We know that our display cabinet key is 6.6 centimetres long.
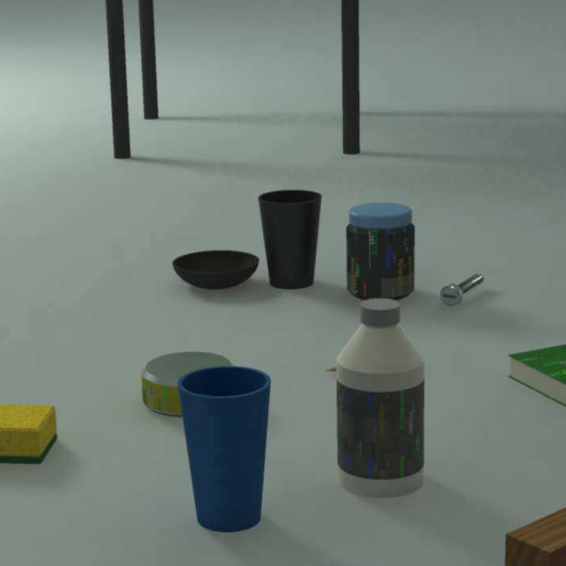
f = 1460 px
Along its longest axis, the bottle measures 15.1 centimetres.
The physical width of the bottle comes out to 6.5 centimetres.
